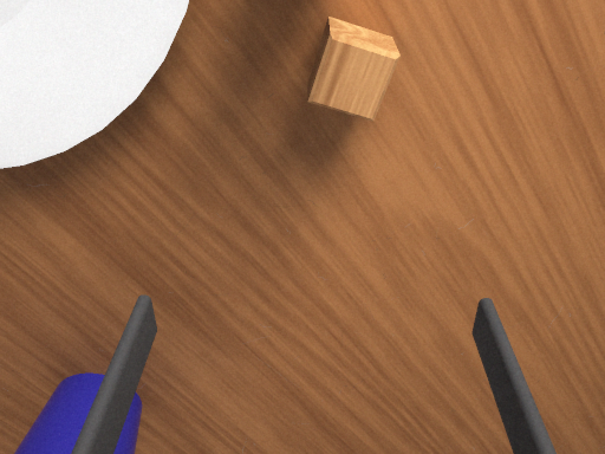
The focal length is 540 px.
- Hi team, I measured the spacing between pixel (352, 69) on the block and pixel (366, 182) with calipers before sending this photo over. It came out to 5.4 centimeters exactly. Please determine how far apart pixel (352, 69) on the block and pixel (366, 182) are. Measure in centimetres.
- 5.4 centimeters
